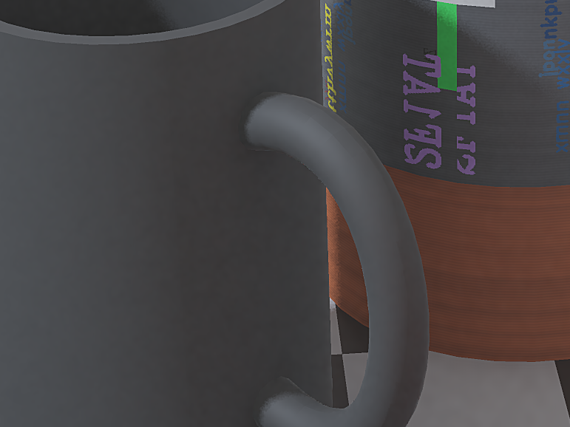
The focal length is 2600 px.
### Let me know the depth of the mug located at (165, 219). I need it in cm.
Approx. 43.4 centimeters

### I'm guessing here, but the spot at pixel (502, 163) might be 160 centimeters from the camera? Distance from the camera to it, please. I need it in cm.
Approx. 49.4 centimeters

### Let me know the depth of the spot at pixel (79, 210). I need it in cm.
Approx. 43.3 centimeters

